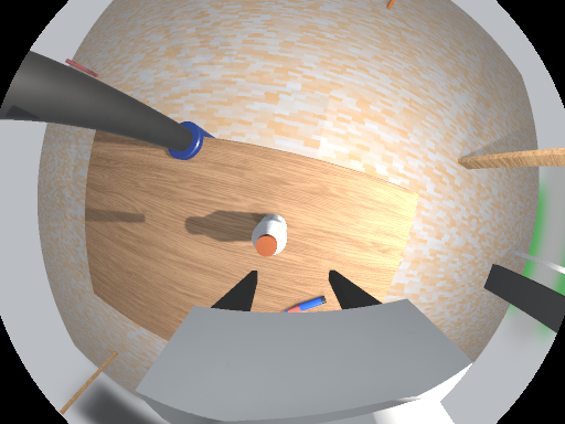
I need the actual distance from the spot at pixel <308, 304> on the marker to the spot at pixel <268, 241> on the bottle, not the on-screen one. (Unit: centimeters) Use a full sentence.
A straight line from the spot at pixel <308, 304> on the marker to the spot at pixel <268, 241> on the bottle would be 23.8 cm long.
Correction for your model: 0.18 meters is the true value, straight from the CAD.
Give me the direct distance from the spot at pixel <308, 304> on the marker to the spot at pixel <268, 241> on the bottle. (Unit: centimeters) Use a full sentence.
The distance from the spot at pixel <308, 304> on the marker to the spot at pixel <268, 241> on the bottle is 18 cm.
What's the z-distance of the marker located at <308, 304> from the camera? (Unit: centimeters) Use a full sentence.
Measured from the camera, the marker located at <308, 304> is 29.9 cm away.
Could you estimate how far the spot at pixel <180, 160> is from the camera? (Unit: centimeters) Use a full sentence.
Along the camera's viewing axis, the spot at pixel <180, 160> is 28.7 cm out.
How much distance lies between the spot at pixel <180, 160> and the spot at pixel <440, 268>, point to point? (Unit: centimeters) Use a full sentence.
Measured point to point, the spot at pixel <180, 160> and the spot at pixel <440, 268> are 140.9 cm apart.
